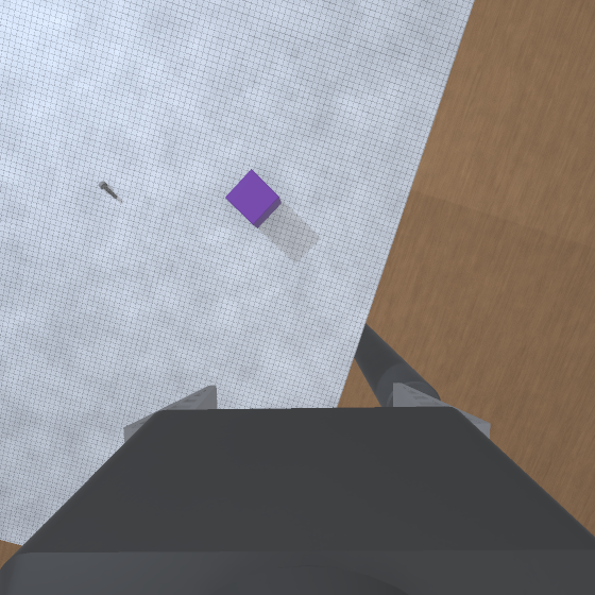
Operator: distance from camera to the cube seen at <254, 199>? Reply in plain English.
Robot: Close to 433 millimetres.
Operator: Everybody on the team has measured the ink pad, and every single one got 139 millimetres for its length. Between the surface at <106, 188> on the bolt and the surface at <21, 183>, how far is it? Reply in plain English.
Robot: The distance is about 135 millimetres.
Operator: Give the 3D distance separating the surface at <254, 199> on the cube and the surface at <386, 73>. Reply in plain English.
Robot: Just about 273 millimetres.
